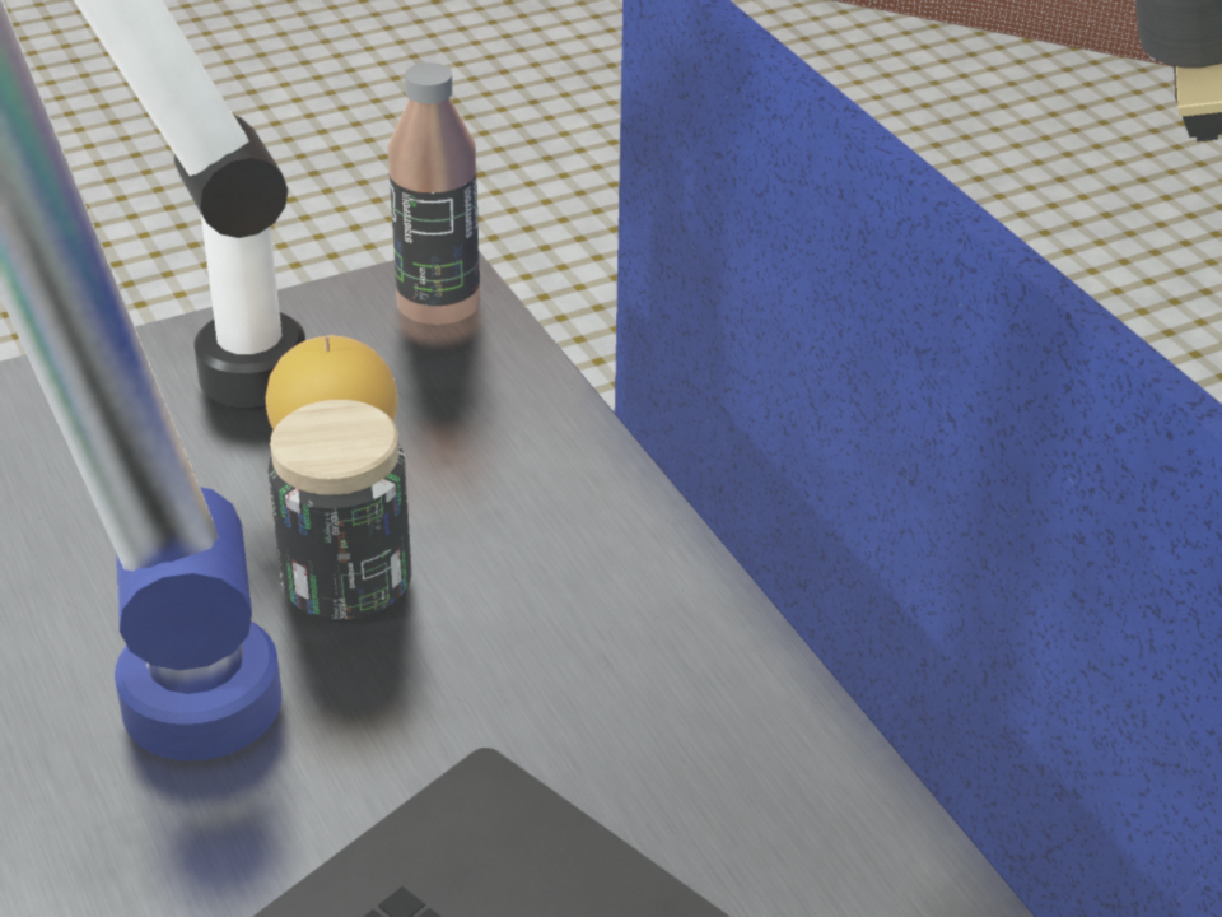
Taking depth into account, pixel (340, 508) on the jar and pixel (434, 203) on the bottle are 29.8 cm apart.
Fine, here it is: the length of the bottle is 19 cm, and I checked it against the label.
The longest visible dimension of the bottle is 19 cm.
